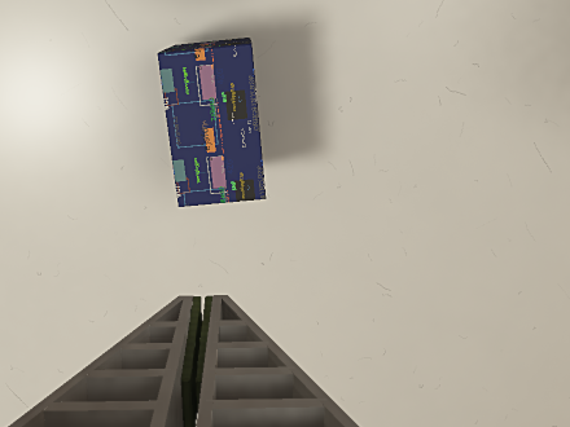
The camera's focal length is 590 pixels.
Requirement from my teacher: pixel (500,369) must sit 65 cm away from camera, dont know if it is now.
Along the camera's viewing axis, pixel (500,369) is 52 cm out.
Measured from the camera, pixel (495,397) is 53 cm away.
